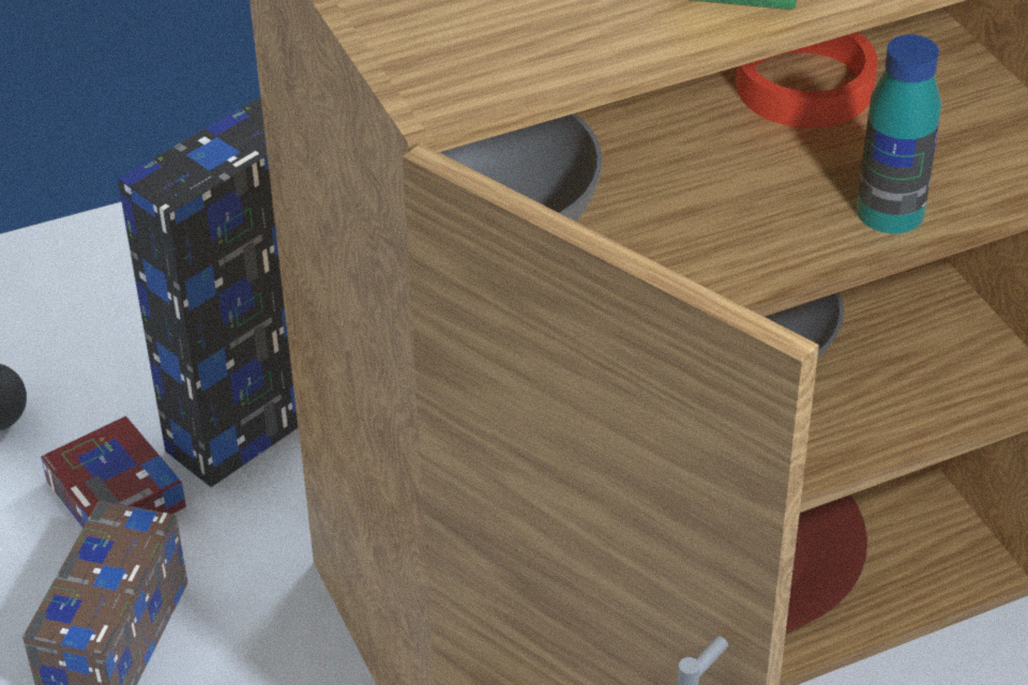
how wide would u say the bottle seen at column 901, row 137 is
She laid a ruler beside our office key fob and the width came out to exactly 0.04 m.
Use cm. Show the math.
Distance from the camera ~ 129.2 cm
Edge pixels: (867, 129), (936, 138)
Span in pixels = sqrt((936 - 867)**2 + (138 - 129)**2) = 70 px
Focal length ~ 2170 px
True span = distance from the camera * span in pixels / focal length = 129.2 * 70 / 2170 = 4.2 cm
